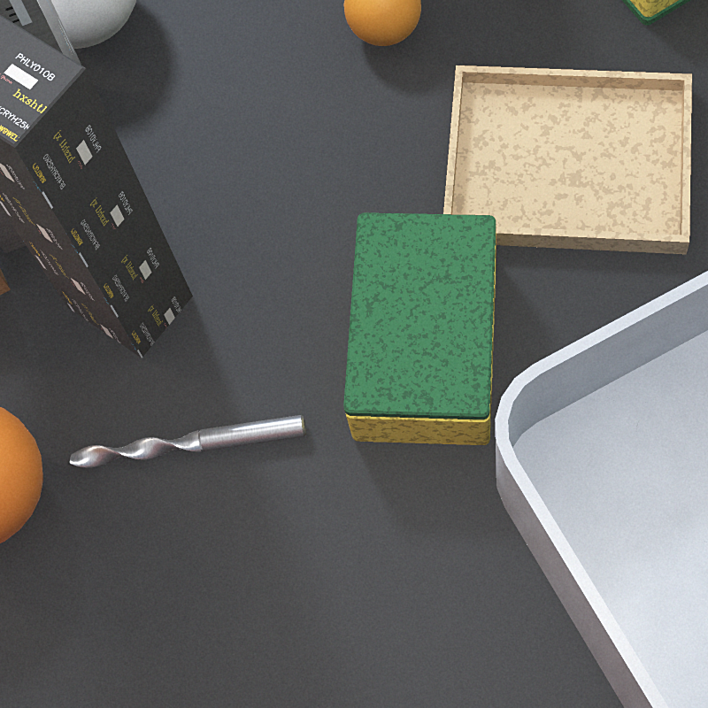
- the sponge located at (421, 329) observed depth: 0.64 m
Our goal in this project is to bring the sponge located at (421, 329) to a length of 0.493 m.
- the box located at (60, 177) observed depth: 0.543 m
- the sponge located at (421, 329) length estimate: 0.102 m
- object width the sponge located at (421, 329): 0.063 m
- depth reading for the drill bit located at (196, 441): 0.664 m
